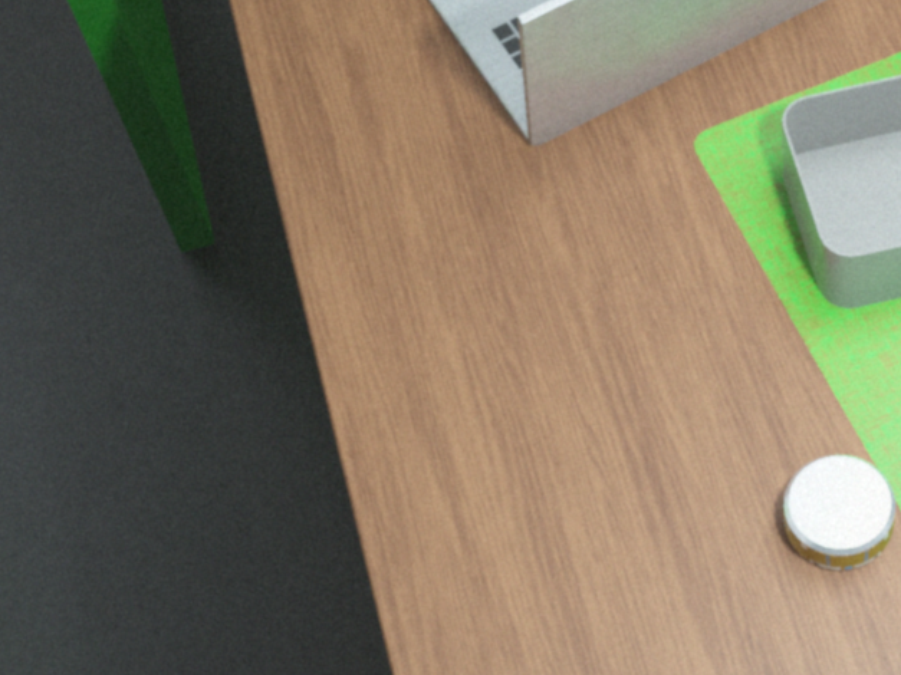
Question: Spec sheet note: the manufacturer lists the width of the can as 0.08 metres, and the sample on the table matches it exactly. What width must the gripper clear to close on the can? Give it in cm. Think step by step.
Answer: True size = 8.0 cm, as given
So the width is 8.0 cm.
